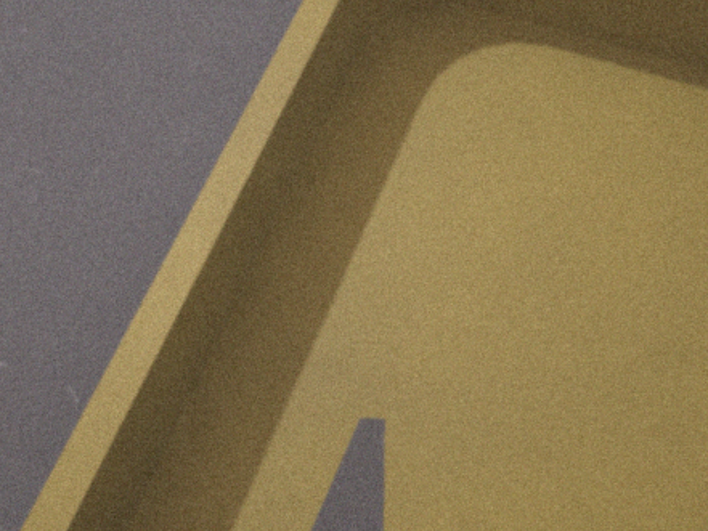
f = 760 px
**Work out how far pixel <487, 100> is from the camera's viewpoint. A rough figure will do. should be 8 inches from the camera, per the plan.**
7 inches

